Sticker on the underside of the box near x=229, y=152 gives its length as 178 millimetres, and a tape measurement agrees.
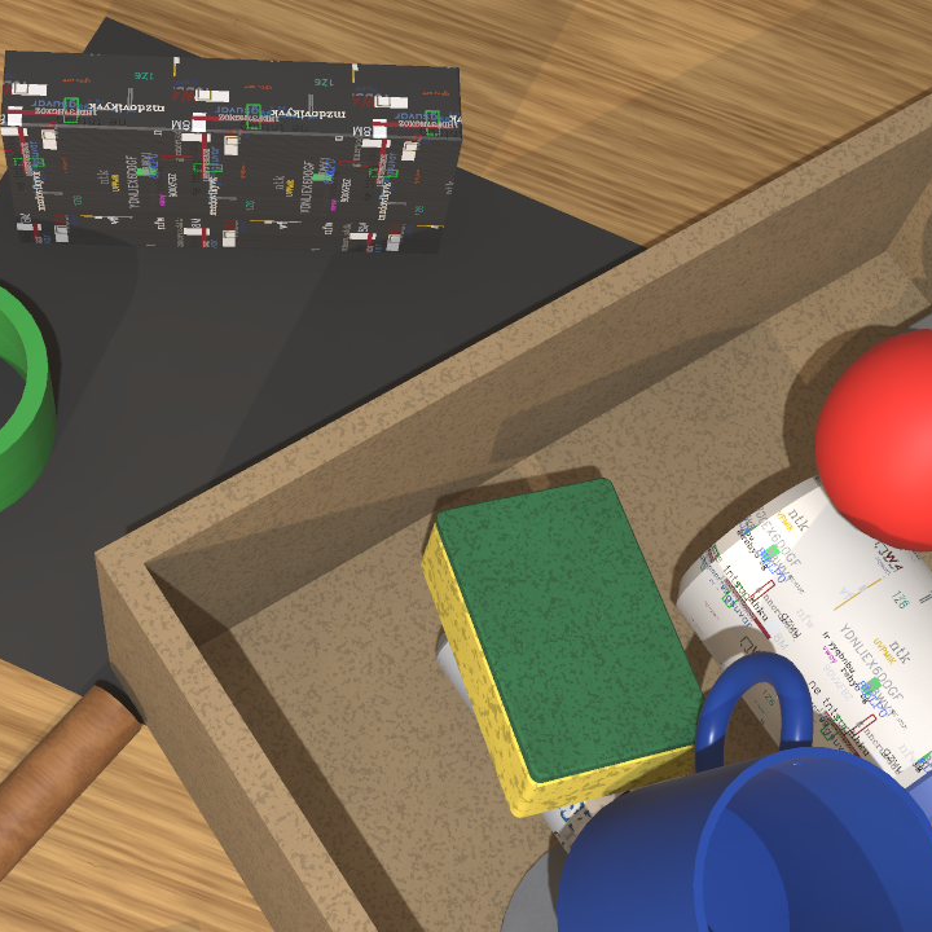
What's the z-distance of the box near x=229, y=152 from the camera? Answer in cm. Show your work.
Real size ~ 17.8 cm, as given
Edges: (4, 146), (457, 163)
Size in the image = sqrt((457 - 4)**2 + (163 - 146)**2) = 453 px
Focal length ~ 1920 px
Depth = focal length * real size / size in the image = 1920 * 17.8 / 453 = 75.4 cm
